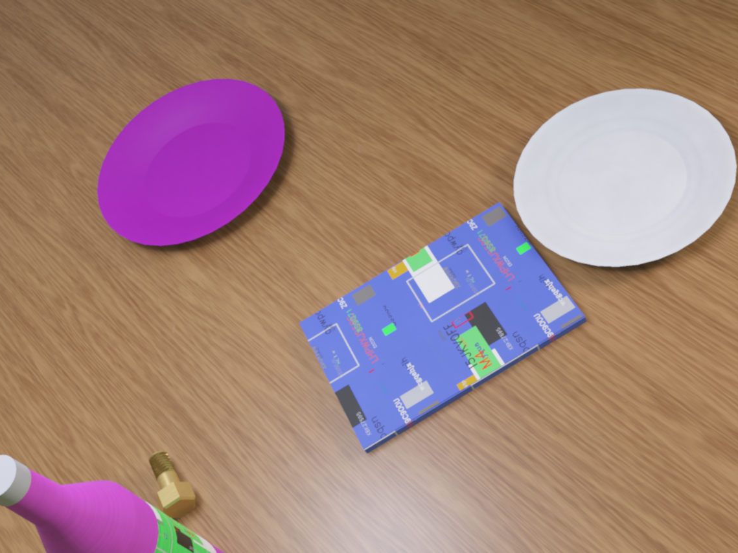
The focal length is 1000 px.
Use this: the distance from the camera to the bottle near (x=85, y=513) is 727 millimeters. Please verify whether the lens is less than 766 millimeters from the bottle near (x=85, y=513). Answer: Yes
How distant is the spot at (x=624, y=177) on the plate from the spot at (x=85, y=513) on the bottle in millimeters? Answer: 595
